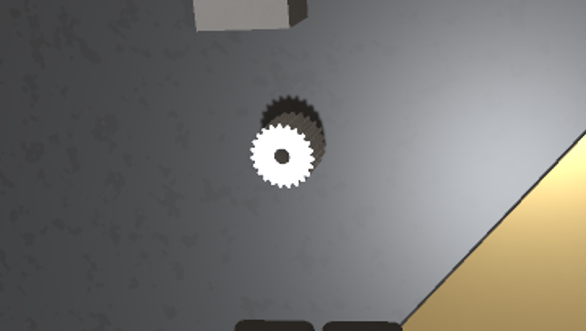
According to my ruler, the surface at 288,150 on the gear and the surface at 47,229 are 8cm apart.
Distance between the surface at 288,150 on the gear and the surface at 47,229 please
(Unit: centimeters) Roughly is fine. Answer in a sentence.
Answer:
You said it's 8cm.
